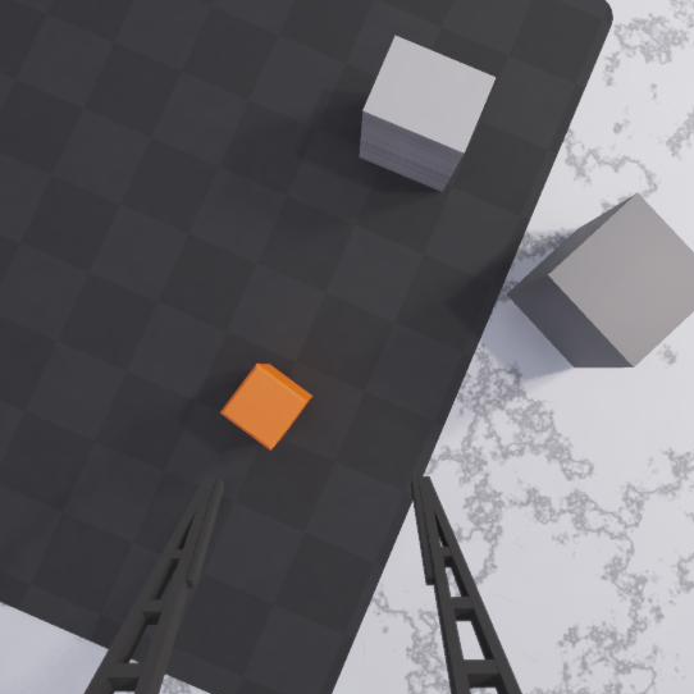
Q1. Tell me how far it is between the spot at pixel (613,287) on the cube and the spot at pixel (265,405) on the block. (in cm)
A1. 16.5 cm

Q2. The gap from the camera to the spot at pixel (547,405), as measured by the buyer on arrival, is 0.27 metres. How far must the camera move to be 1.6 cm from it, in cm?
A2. 25.4 cm

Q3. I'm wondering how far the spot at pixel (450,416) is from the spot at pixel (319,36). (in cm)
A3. 22.7 cm

